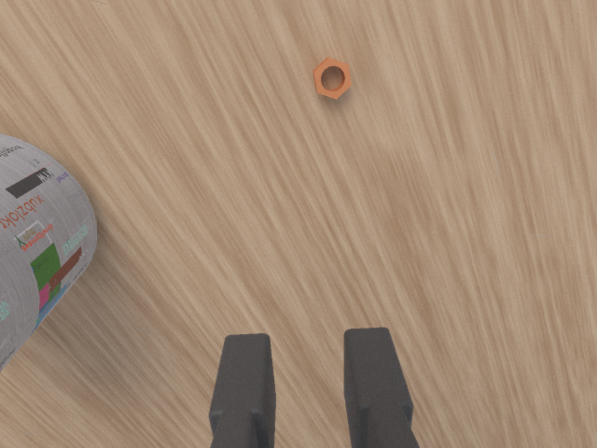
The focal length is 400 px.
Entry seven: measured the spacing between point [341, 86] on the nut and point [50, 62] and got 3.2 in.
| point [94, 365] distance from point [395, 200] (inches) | 5.2 |
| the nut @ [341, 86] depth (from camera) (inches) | 4.4 |
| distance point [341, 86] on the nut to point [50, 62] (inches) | 3.2 |
